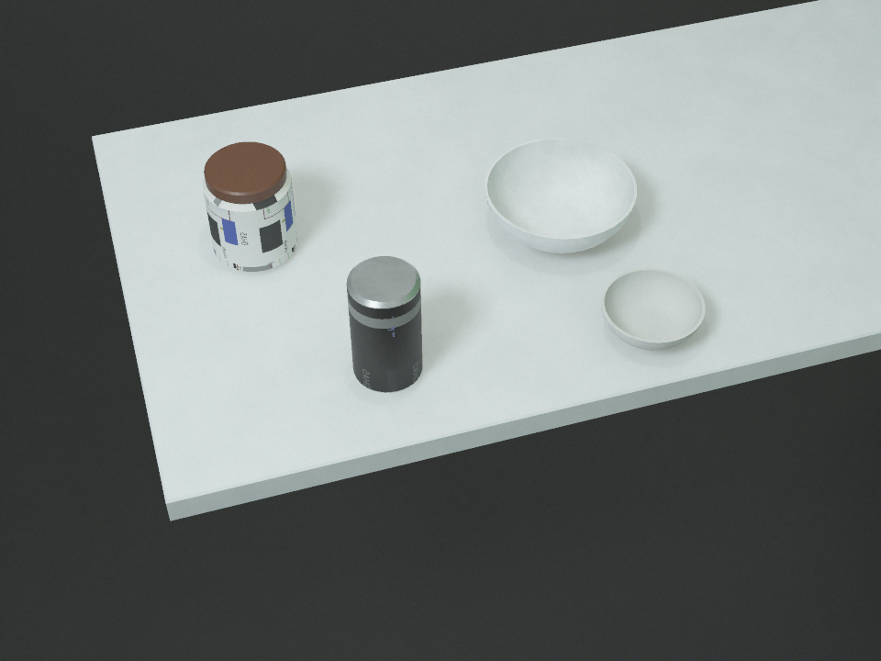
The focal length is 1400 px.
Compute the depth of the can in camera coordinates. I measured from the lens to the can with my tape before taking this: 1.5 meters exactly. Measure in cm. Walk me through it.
Distance from the camera = 150.0 cm (your figure)
There's nothing to calculate: the depth is 150.0 cm.
